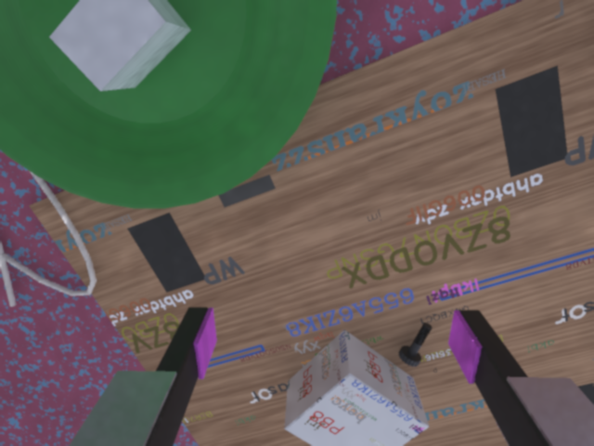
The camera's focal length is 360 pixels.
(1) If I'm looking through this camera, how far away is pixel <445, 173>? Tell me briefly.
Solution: 19.9 cm.
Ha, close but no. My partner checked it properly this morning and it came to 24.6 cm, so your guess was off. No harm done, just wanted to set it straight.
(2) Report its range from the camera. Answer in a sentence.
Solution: The depth is 24.6 cm.
